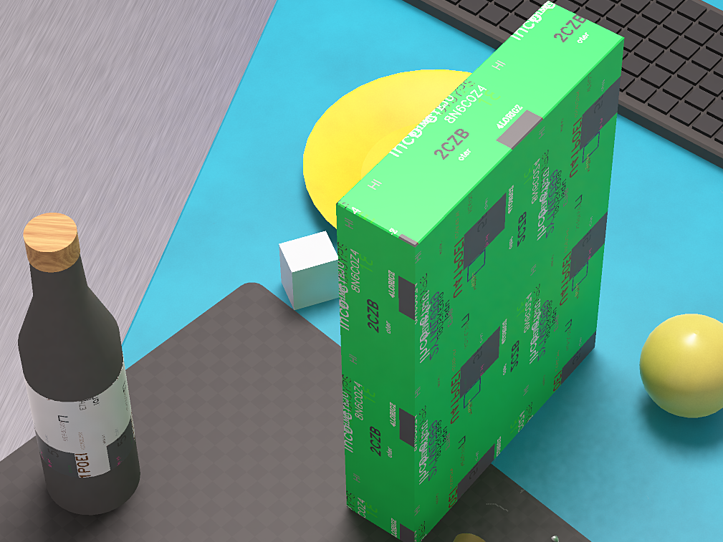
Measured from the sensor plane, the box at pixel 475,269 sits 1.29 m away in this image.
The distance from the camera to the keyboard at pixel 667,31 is 1.7 m.
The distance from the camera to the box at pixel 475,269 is 1.29 m.
